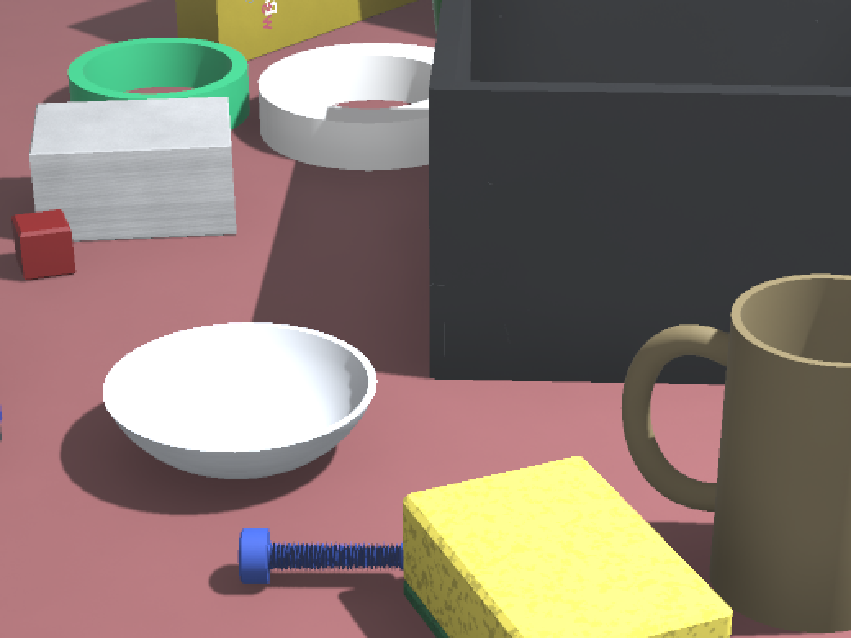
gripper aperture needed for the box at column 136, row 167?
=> Approximately 88 millimeters.
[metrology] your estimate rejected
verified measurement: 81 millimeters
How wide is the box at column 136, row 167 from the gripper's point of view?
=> It's 81 millimeters, as stated.
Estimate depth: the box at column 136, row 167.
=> It's 862 millimeters away.
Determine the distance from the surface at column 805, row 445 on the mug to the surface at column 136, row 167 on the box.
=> 368 millimeters
